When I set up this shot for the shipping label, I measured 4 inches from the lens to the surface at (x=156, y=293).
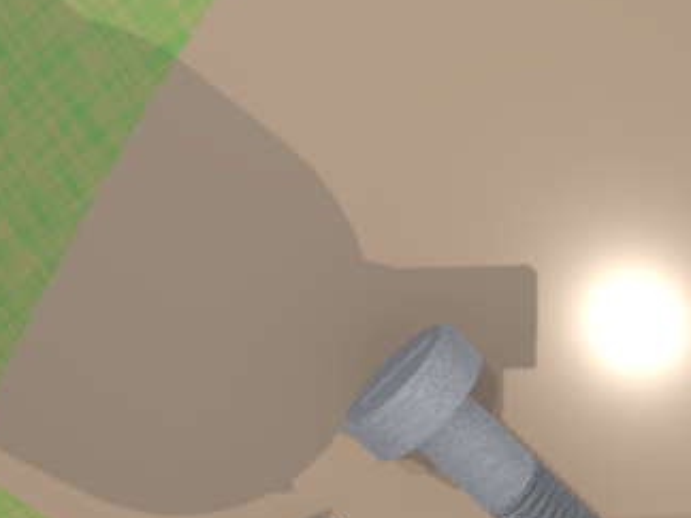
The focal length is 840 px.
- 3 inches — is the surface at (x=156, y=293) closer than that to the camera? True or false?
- False.
